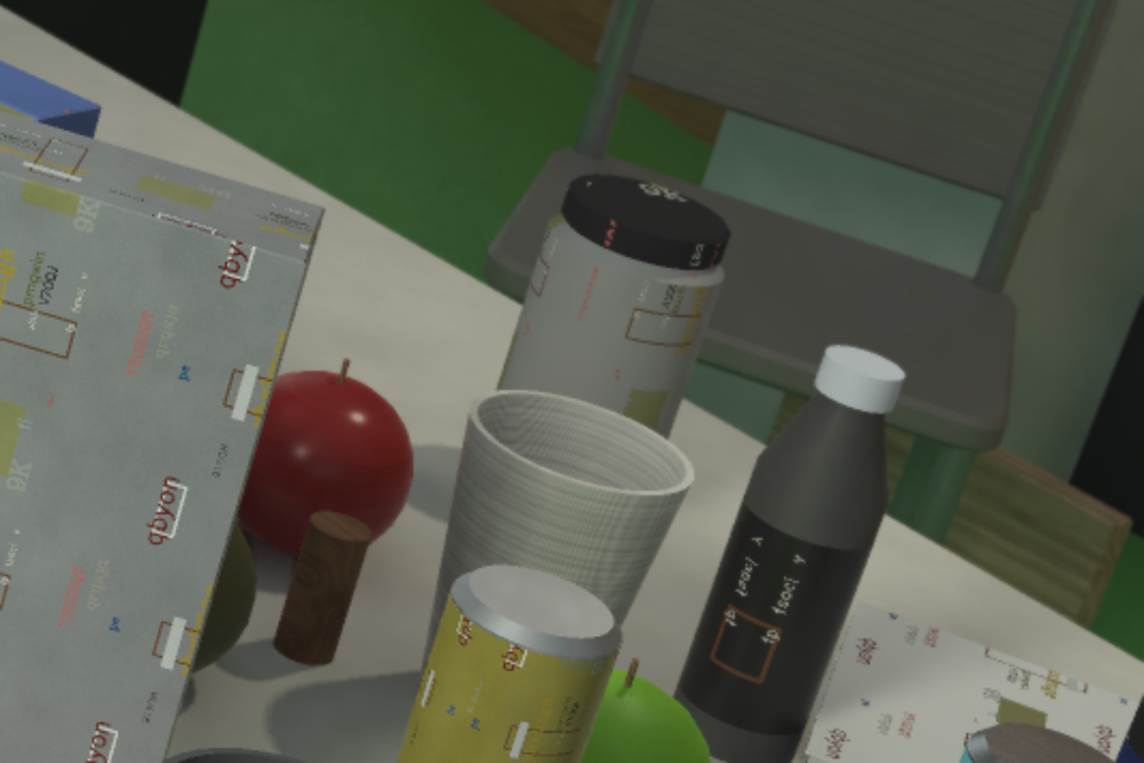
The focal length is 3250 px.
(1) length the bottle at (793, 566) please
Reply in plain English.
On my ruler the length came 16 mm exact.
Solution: 16 mm can't be right. It looks like about 16.3 centimetres.
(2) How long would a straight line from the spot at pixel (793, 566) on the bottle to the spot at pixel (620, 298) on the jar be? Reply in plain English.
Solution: About 19.6 centimetres.
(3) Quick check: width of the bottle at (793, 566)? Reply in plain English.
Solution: 5 centimetres, roughly.
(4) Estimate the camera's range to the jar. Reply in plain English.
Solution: 134.8 centimetres or so.
